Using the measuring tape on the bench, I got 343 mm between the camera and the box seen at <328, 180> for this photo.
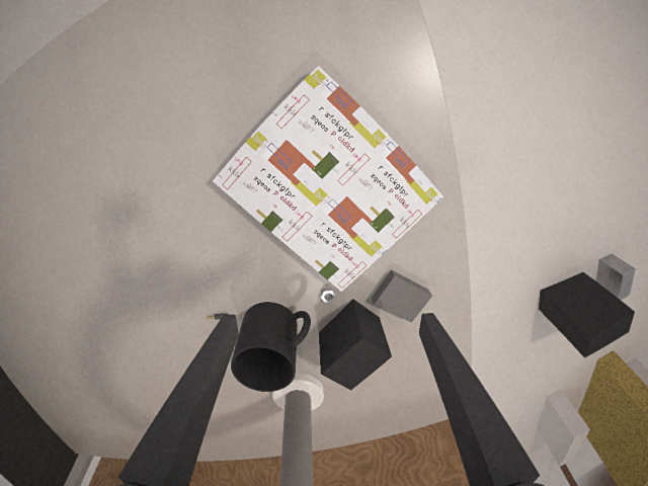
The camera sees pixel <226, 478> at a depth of 642 mm.
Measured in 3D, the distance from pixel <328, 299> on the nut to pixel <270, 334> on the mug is 96 mm.
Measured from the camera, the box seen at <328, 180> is 343 mm away.
